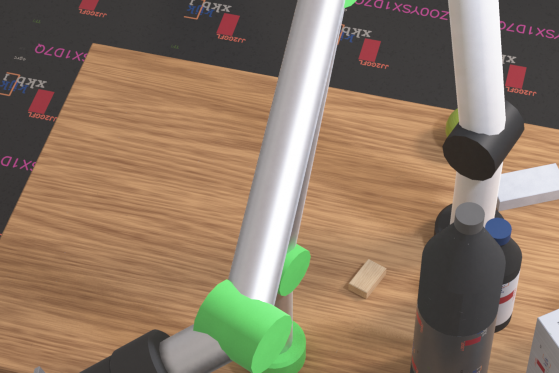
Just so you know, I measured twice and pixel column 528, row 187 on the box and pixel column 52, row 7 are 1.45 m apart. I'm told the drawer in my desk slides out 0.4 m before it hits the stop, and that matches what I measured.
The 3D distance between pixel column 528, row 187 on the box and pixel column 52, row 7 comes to 1.45 m.
